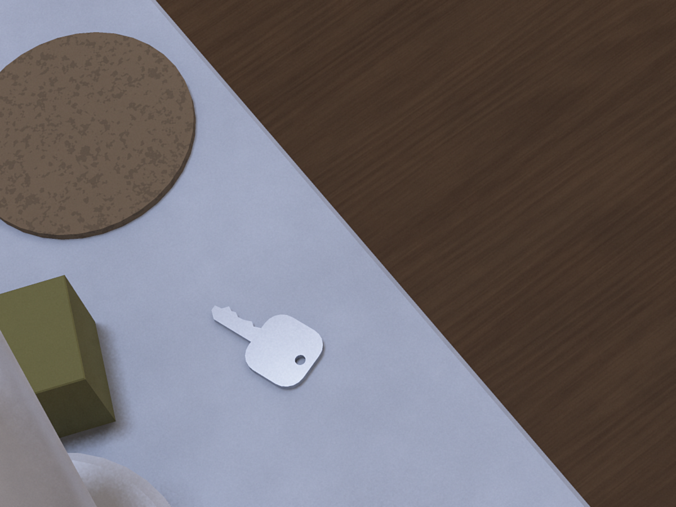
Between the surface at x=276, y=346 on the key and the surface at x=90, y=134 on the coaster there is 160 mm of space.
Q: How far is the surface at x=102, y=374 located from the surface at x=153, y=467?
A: I get 52 mm.
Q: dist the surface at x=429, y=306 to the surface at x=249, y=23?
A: 518 mm
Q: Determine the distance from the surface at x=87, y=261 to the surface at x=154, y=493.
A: It comes to 153 mm.
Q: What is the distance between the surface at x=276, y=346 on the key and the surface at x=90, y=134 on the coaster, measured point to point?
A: Based on your figure, 160 mm.
